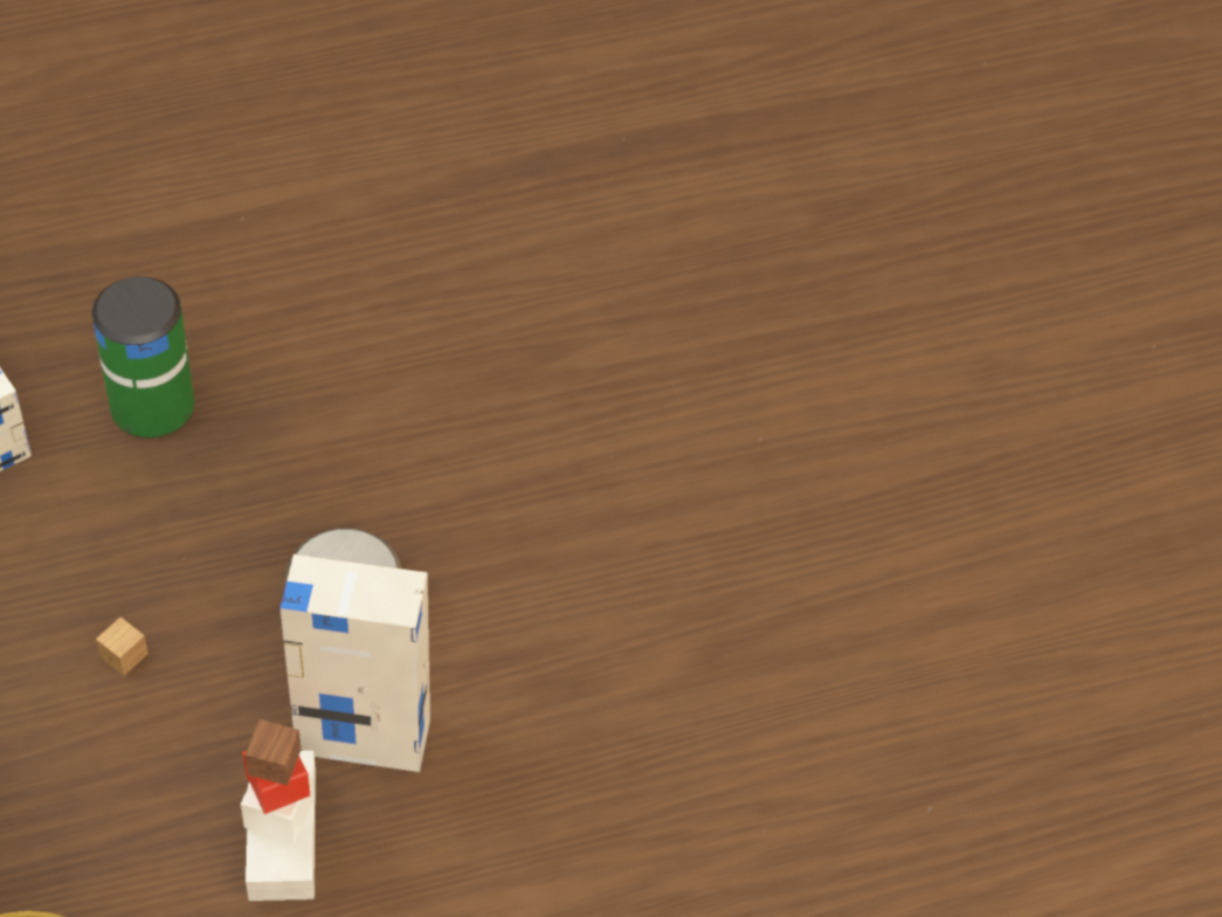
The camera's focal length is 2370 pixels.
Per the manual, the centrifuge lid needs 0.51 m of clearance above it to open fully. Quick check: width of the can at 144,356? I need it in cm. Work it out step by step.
Distance from the camera ≈ 177.1 cm
Endpoints: (101, 364), (186, 350)
Size in the image = √((186 - 101)² + (364 - 350)²) = 86 px
True size = distance from the camera · size in the image / focal length = 177.1 · 86 / 2370 = 6.4 cm
